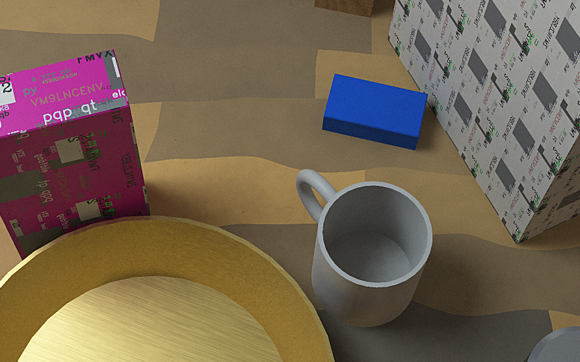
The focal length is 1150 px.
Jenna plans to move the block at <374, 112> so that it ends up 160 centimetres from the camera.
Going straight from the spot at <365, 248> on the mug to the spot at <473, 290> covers 7.8 centimetres.
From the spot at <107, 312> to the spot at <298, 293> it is 13.3 centimetres.
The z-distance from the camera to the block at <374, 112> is 81.6 centimetres.
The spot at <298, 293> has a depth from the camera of 73.1 centimetres.
